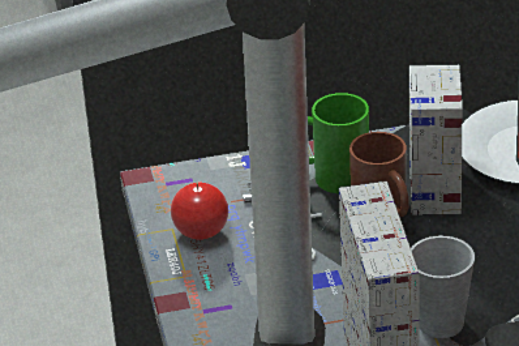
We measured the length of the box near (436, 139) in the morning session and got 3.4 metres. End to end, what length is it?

It looks closer to 0.18 metres, so I'd double-check that 3.4 metres.

